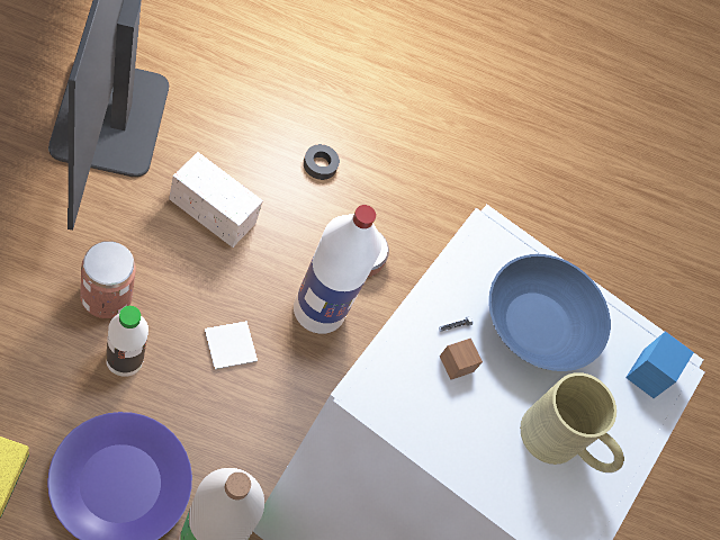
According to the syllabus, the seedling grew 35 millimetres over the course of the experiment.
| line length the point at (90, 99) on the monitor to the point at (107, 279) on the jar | 268 millimetres |
